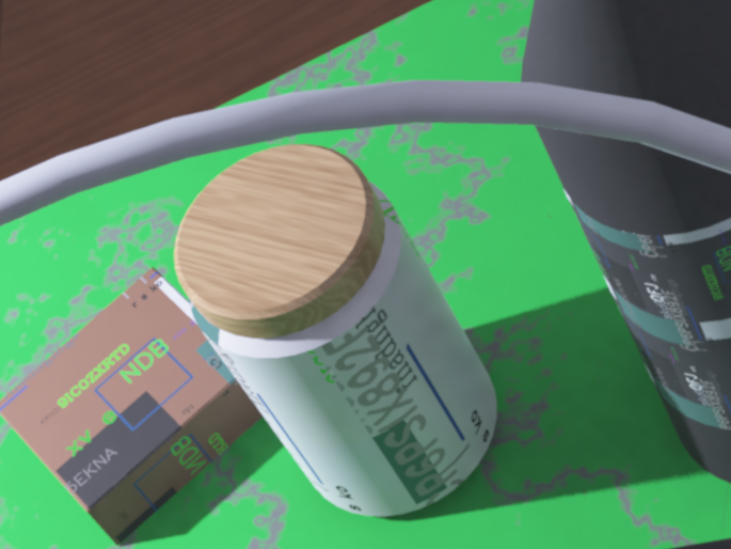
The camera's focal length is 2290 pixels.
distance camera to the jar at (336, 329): 0.727 m
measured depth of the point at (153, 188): 0.951 m
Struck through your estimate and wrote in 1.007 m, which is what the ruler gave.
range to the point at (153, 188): 1.007 m
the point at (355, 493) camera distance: 0.848 m
